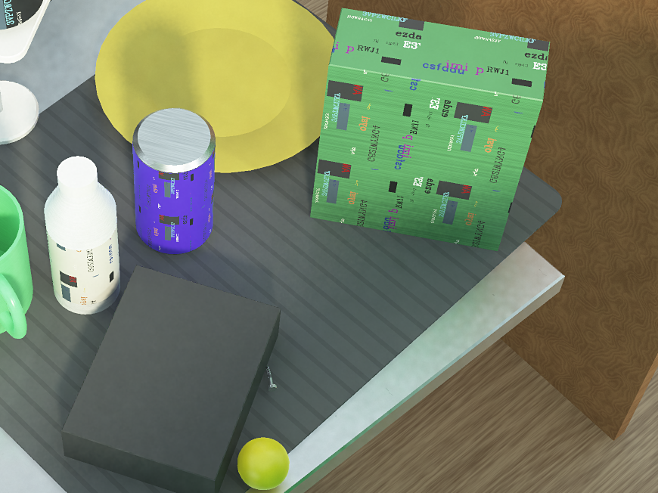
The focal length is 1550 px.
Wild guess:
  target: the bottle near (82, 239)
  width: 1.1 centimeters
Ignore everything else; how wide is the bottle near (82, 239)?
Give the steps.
Distance from the camera ~ 120.9 cm
Opposite edges: (47, 237), (117, 233)
Apparent size = sqrt((117 - 47)**2 + (237 - 233)**2) = 70 px
Physical size = distance from the camera * apparent size / focal length = 120.9 * 70 / 1550 = 5.5 cm
